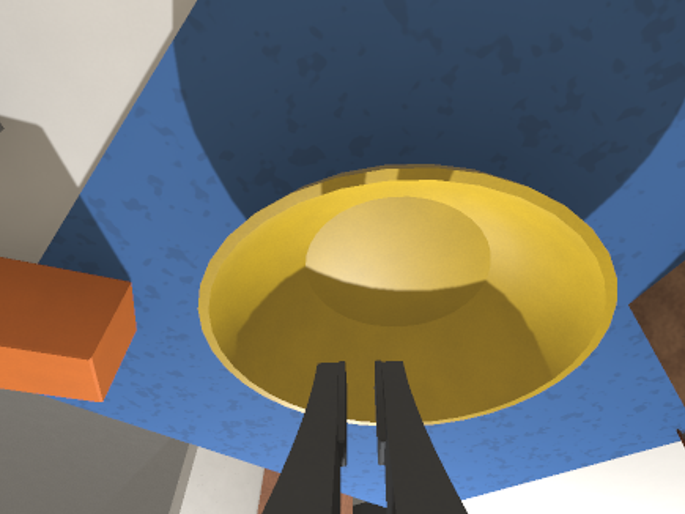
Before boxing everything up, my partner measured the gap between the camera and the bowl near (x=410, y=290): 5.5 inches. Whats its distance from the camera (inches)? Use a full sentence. The range from the camera to the bowl near (x=410, y=290) is 5.5 inches.
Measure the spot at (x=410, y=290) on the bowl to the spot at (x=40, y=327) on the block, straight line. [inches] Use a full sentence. The straight-line distance between the spot at (x=410, y=290) on the bowl and the spot at (x=40, y=327) on the block is 4.4 inches.
